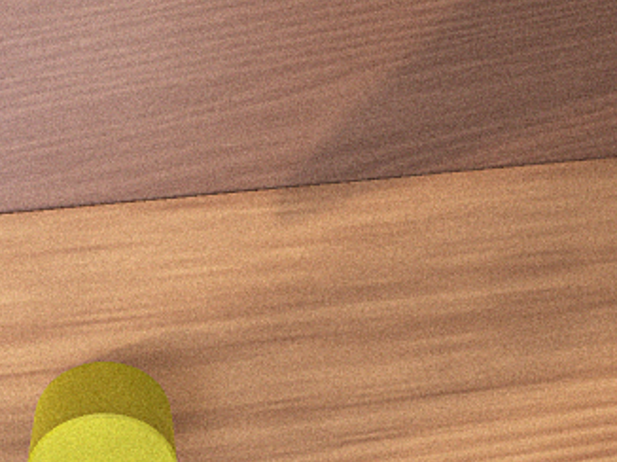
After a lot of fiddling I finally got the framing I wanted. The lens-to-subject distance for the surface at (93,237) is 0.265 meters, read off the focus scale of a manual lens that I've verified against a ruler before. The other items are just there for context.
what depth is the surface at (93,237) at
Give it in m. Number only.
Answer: 0.265
